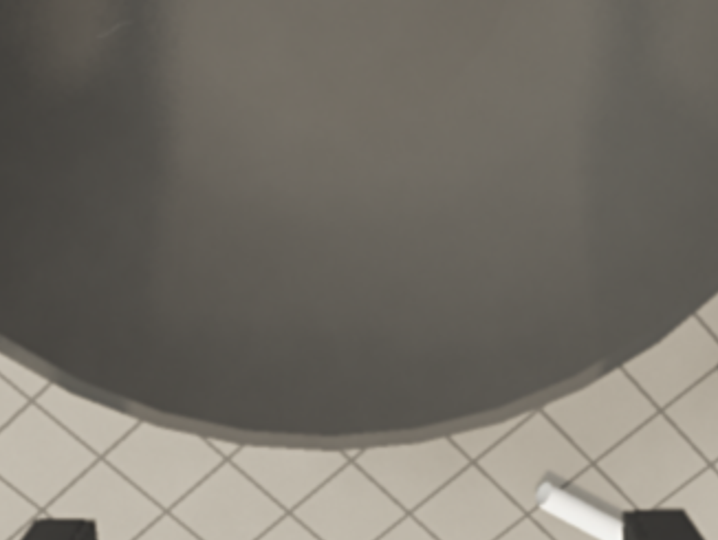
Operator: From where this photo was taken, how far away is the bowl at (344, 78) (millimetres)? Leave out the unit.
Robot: 151
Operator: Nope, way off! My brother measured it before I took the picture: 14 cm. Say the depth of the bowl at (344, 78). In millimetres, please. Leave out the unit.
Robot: 140
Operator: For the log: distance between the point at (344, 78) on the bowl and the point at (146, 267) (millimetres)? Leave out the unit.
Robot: 50
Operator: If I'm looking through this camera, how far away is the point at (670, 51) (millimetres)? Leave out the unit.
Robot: 126
